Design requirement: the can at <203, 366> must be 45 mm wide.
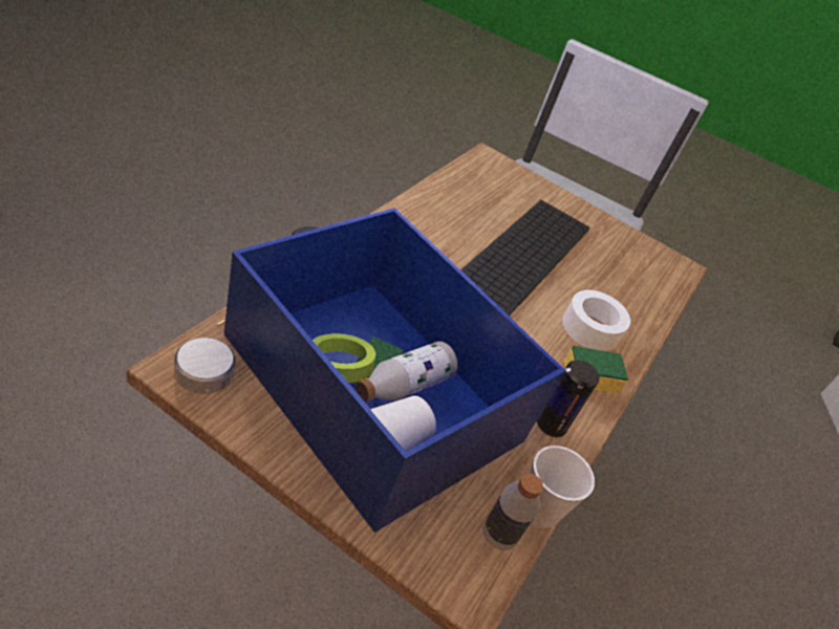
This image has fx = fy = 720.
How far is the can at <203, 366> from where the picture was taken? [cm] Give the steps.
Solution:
Physical size ≈ 8.2 cm
Edges: (174, 365), (234, 365)
Size in the image = 234 - 174 = 60 px
Depth = focal length · physical size / size in the image = 720 · 8.2 / 60 = 98.4 cm
